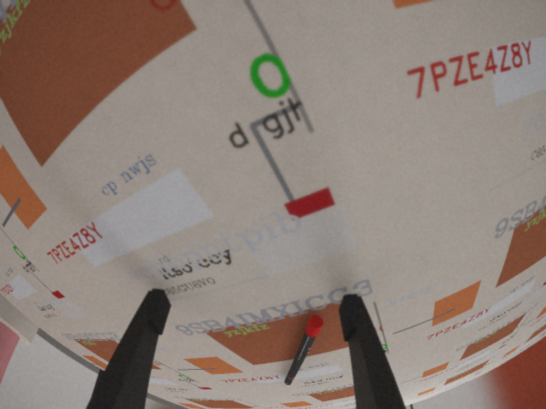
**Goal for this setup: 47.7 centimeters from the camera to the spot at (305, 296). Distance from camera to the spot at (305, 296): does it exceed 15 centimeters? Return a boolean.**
False

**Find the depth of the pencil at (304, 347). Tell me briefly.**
Measured from the camera, the pencil at (304, 347) is 15 centimeters away.

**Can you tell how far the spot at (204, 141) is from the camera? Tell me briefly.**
The spot at (204, 141) is at a depth of 8.1 centimeters.

